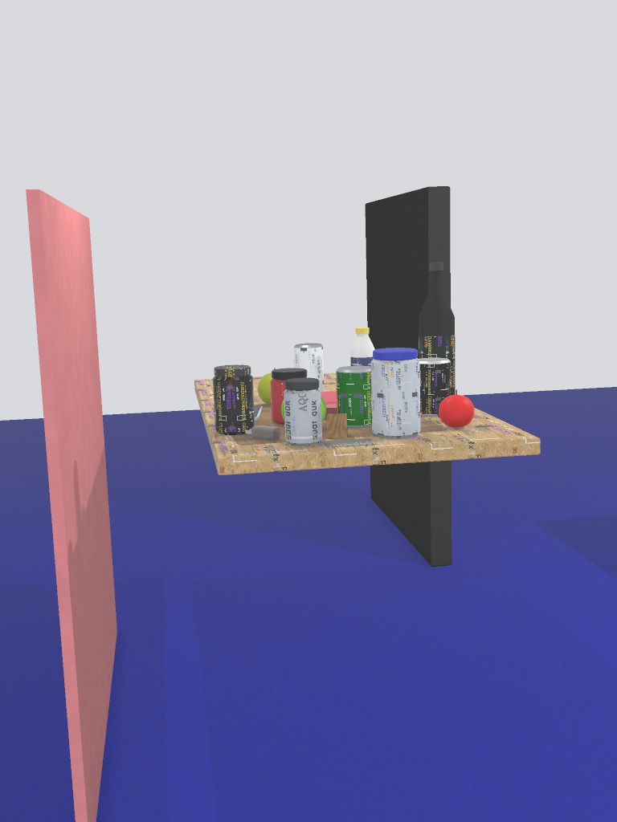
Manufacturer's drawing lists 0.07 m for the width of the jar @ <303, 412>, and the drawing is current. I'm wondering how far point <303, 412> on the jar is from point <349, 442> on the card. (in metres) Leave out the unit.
0.11
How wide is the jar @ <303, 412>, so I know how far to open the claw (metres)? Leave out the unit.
0.07
